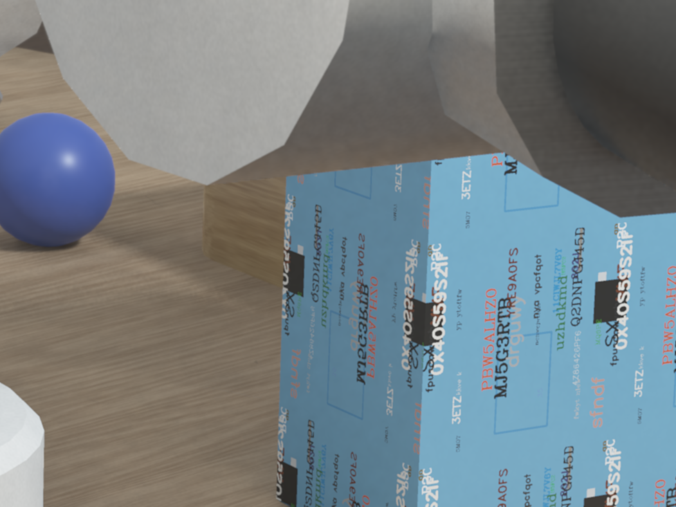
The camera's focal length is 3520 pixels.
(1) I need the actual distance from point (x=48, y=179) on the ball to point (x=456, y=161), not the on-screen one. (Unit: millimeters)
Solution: 327 mm
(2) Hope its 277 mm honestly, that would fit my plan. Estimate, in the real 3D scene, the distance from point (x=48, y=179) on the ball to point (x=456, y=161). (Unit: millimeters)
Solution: 327 mm
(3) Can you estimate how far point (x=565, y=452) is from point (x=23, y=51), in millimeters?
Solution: 681 mm
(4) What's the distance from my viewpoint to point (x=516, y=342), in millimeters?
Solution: 823 mm
